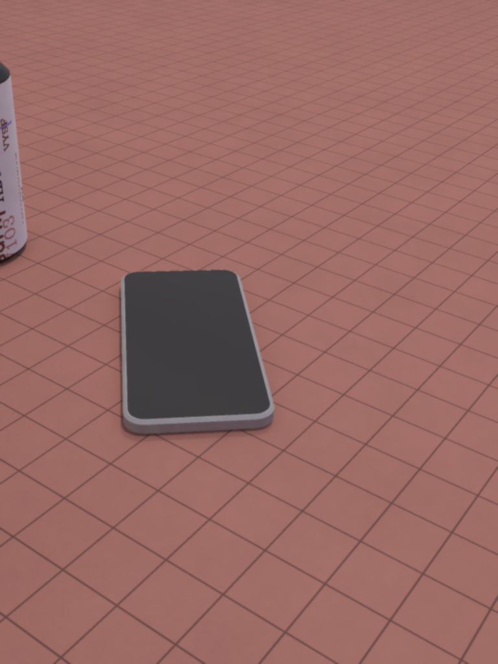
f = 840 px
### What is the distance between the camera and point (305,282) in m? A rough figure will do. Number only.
0.5

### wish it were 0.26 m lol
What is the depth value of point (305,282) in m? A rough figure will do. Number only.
0.5

